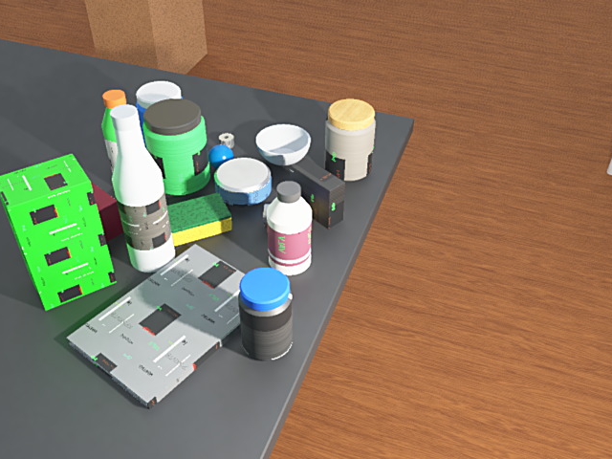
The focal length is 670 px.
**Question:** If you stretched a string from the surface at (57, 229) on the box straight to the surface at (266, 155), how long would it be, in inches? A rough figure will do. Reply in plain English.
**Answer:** From the surface at (57, 229) on the box to the surface at (266, 155) it is 15 inches.

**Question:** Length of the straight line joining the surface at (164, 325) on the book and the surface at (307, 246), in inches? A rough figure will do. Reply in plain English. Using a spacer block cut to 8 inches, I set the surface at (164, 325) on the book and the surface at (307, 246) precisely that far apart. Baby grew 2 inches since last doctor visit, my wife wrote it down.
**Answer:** Going straight from the surface at (164, 325) on the book to the surface at (307, 246) covers 8 inches.

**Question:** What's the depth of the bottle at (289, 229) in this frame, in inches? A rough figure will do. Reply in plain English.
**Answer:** The bottle at (289, 229) has a depth from the camera of 32 inches.

